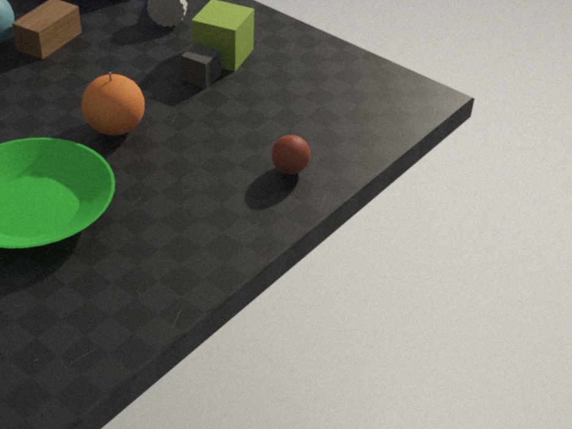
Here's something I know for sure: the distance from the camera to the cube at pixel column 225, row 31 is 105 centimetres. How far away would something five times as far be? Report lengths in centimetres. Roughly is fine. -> 525 centimetres
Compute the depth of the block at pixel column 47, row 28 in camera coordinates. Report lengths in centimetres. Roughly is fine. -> Around 107 centimetres
